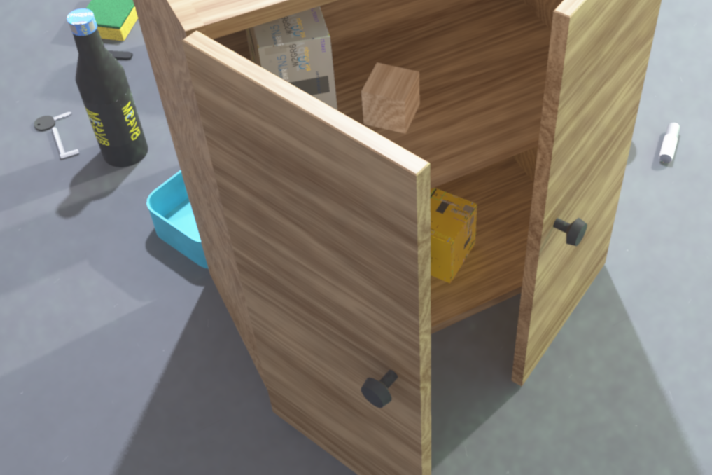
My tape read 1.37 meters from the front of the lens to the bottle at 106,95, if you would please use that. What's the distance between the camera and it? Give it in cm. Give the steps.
Distance from the camera ≈ 137.0 cm (from the question)
So the depth is 137.0 cm.
